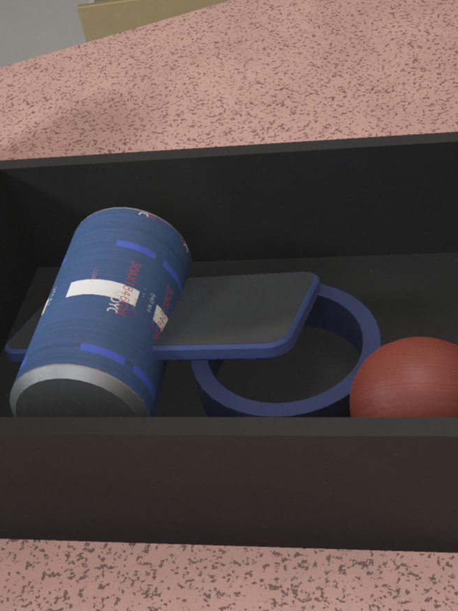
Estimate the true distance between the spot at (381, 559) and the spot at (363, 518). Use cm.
That's roughly 2.4 cm.

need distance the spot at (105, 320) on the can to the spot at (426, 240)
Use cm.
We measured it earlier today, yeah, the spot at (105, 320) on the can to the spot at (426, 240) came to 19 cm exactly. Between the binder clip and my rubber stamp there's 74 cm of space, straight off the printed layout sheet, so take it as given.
It comes to 19 cm.

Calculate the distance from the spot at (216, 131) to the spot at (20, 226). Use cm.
I get 17.3 cm.

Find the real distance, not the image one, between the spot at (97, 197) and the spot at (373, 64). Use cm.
26.6 cm

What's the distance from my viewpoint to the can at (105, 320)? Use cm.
Depth: 42.6 cm.

